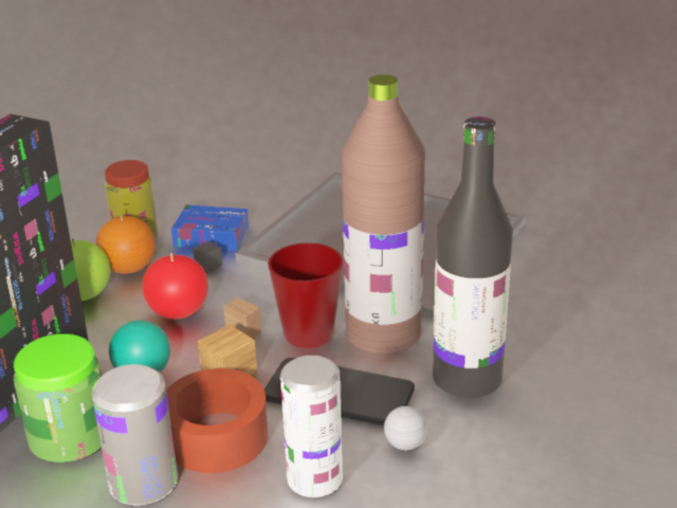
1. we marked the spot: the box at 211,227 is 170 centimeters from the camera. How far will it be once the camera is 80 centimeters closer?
90 centimeters
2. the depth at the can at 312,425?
Approximately 116.3 centimeters
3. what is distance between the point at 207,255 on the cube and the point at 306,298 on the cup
Approximately 27.6 centimeters
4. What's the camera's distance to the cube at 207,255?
Approximately 163.5 centimeters
